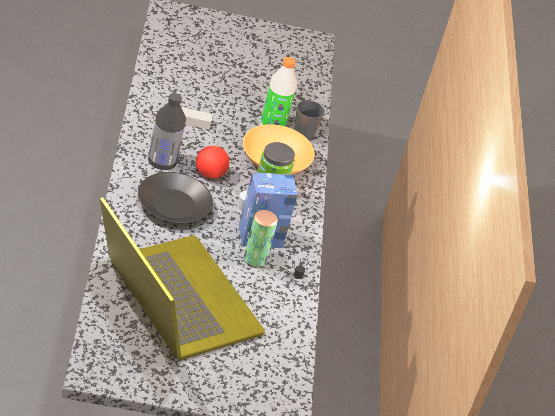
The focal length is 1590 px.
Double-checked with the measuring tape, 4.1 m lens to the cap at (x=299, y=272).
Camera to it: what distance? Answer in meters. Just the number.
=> 4.1
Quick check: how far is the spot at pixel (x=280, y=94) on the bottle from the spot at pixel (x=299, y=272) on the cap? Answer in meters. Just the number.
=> 0.6
